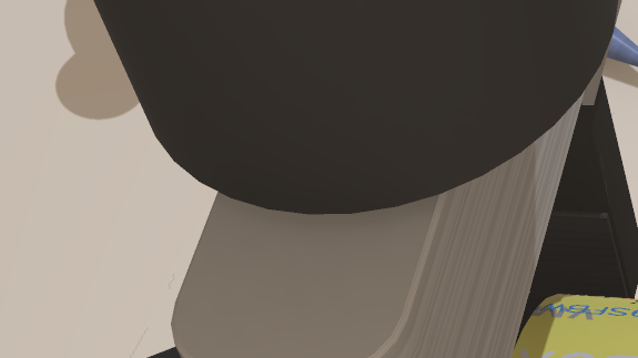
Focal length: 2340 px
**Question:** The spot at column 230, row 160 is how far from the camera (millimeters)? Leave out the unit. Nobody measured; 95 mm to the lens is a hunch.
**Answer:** 270

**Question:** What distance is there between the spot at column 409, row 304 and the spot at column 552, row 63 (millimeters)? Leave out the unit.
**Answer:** 32

